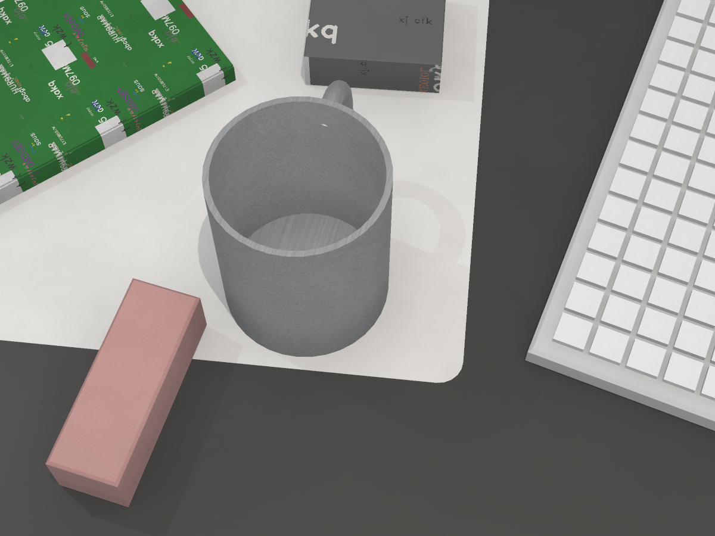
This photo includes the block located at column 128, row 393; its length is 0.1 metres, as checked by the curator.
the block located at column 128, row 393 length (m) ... 0.1
